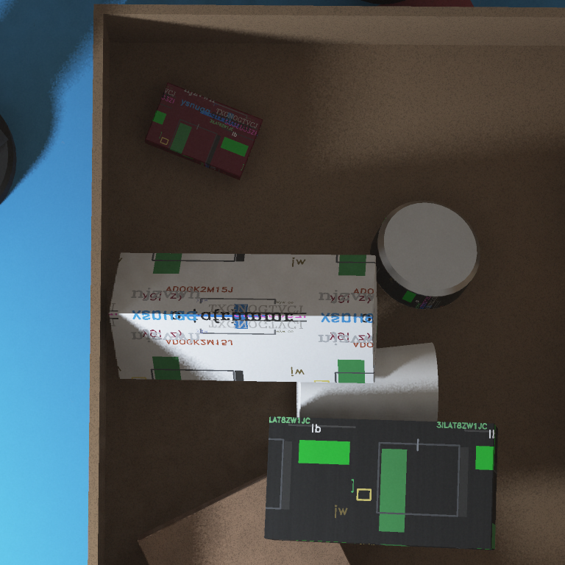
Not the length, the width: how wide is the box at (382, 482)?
About 0.09m.

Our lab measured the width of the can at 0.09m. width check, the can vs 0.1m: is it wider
No.

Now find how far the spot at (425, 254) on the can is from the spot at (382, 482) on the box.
About 0.21m.

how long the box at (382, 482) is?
About 0.19m.

